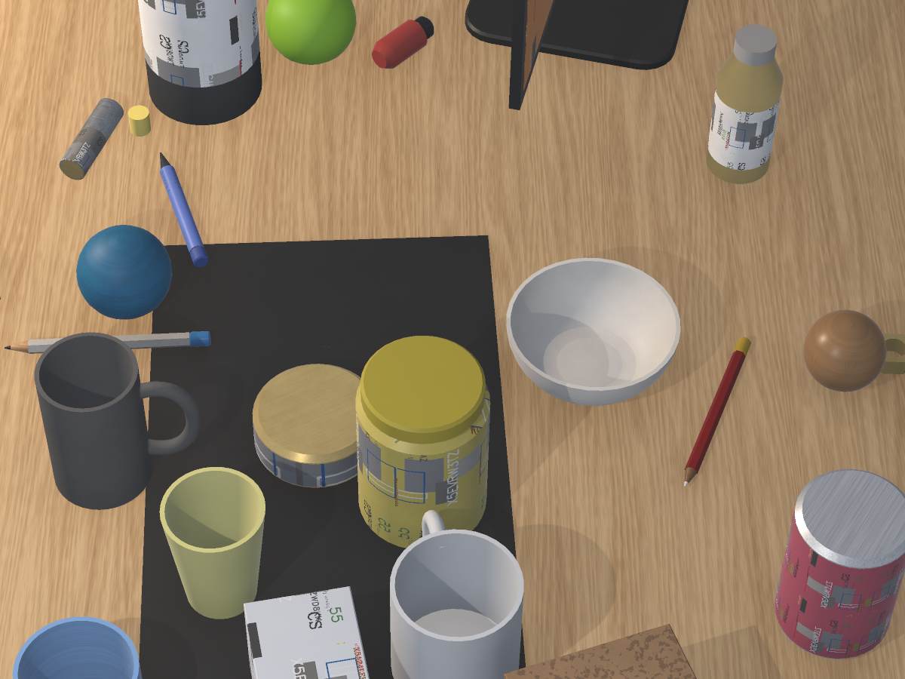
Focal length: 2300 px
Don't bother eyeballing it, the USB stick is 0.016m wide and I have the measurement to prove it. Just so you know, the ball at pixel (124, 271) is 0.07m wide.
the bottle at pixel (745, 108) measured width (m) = 0.05
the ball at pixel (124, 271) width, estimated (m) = 0.07
